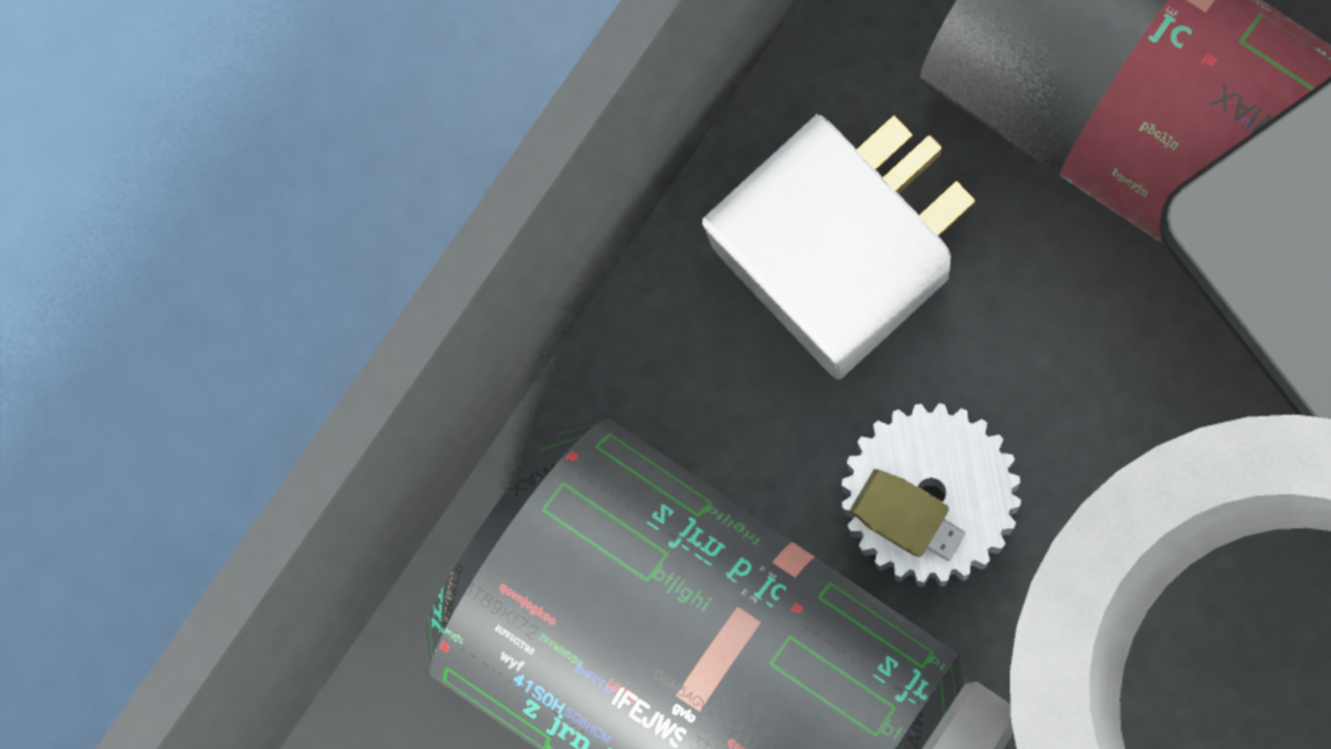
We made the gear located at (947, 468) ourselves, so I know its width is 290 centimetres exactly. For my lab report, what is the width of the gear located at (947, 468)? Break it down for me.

290 centimetres can't be right, so I'll go by the picture.
Depth ≈ 69.3 cm
Opposite edges: (859, 456), (1003, 534)
Apparent size = sqrt((1003 - 859)^2 + (534 - 456)^2) = 164 px
Focal length ≈ 2950 px
Actual size = depth * apparent size / focal length = 69.3 * 164 / 2950 = 3.9 cm
